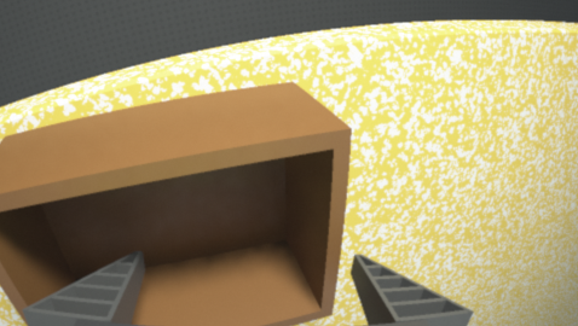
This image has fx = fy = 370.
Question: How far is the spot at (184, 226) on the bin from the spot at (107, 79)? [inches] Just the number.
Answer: 3.3

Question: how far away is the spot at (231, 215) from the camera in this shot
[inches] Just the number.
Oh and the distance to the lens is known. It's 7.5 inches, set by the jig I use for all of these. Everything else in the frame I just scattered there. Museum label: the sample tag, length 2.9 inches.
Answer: 7.5

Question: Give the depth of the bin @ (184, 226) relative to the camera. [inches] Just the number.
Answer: 7.2

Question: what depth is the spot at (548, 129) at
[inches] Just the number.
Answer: 10.2

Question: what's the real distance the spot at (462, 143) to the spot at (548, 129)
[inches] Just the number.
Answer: 4.2

